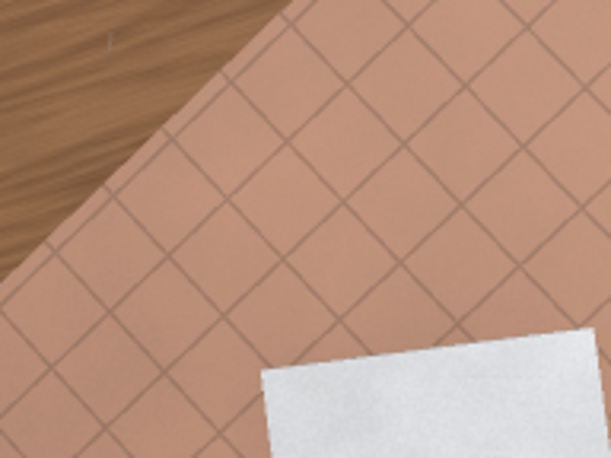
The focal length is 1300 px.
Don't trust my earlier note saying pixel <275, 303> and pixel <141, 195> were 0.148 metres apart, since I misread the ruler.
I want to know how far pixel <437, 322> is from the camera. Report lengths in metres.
0.227 metres.
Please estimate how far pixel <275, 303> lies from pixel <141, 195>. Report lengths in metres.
0.031 metres.
